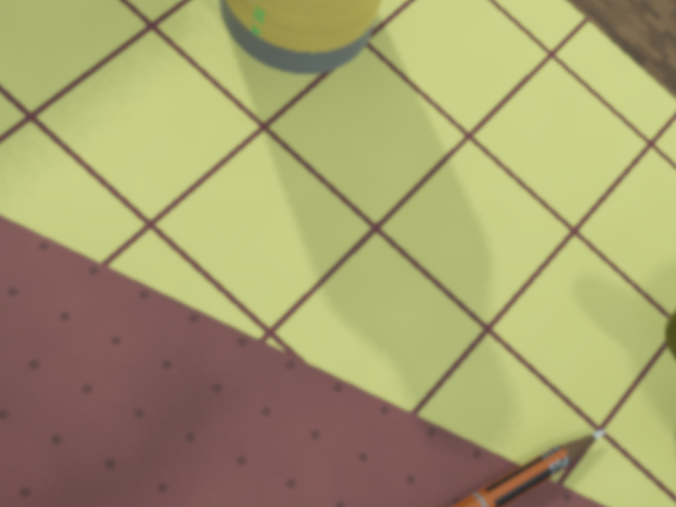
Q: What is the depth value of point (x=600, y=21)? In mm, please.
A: 1523 millimetres
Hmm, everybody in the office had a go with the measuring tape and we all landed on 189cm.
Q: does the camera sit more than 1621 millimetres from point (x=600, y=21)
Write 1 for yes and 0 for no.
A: 1
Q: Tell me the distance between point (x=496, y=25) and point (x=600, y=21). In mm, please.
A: 1530 millimetres
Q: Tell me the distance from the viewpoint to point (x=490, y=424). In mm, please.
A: 398 millimetres
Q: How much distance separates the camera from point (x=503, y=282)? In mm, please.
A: 421 millimetres
